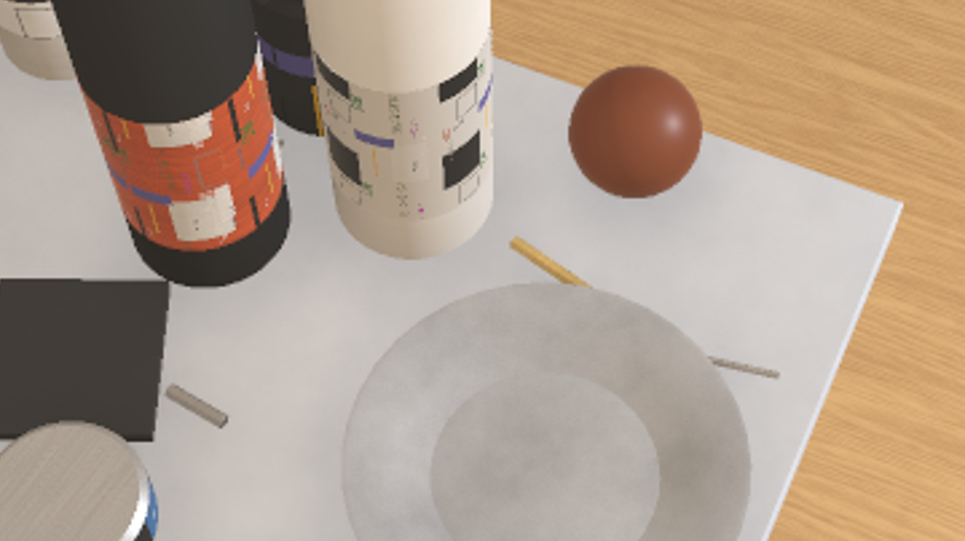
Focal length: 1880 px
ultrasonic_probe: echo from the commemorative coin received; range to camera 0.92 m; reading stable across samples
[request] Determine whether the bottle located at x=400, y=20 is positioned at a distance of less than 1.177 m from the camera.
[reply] Yes
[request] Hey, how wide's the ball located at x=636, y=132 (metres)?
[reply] 0.069 m
